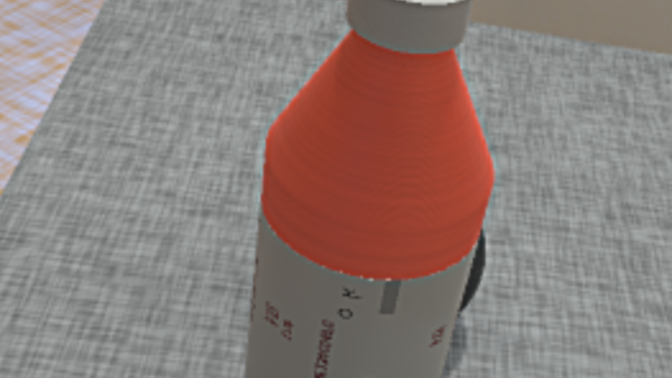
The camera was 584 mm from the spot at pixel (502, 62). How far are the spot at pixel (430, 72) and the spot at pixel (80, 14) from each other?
Approximately 354 mm
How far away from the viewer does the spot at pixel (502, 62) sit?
584 mm
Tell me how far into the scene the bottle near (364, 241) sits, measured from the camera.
Approximately 261 mm
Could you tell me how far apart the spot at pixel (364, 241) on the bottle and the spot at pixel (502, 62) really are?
Approximately 344 mm
